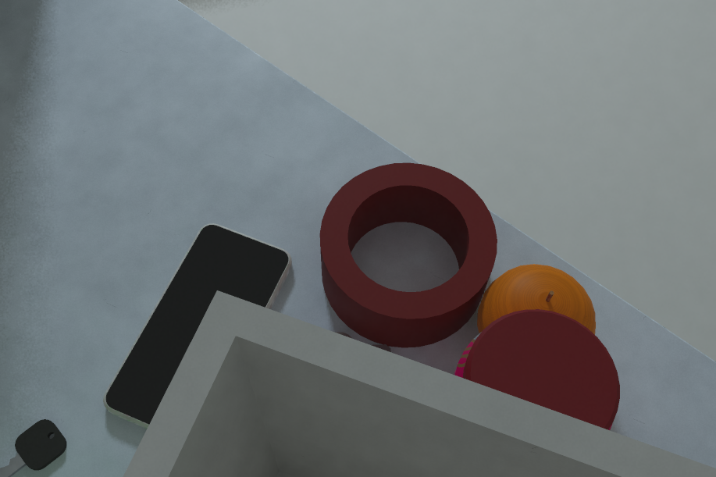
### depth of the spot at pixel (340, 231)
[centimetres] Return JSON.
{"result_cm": 49.8}

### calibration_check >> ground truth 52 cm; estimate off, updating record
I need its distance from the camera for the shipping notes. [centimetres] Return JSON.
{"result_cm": 52}

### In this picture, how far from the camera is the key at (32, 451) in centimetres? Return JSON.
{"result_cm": 49.5}

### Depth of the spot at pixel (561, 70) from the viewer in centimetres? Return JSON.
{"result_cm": 173.4}

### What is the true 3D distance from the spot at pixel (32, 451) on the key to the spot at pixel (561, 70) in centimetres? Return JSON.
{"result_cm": 148.3}

